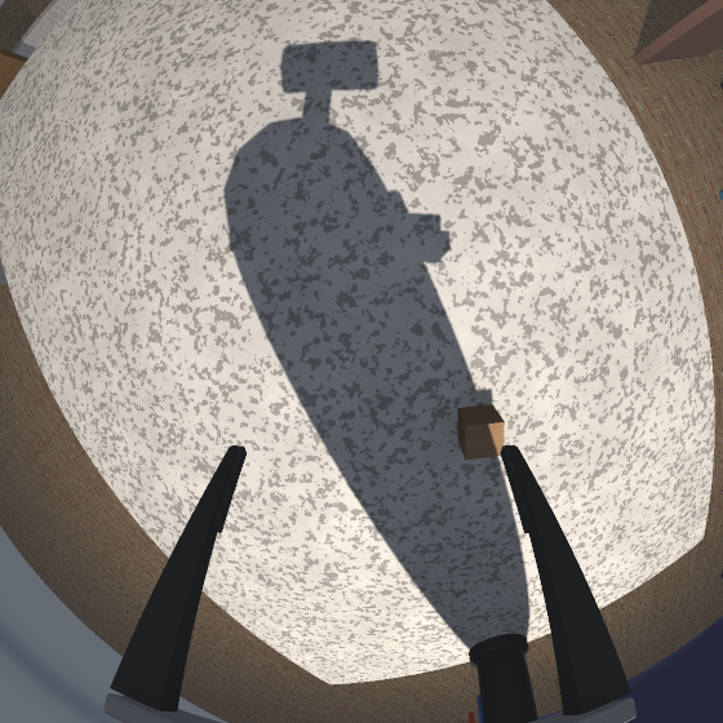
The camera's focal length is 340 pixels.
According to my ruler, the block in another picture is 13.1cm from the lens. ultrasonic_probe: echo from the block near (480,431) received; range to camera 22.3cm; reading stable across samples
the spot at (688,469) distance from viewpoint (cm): 25
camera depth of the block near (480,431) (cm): 22.3
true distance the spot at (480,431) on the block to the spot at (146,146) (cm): 36.5
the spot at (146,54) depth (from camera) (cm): 18.8
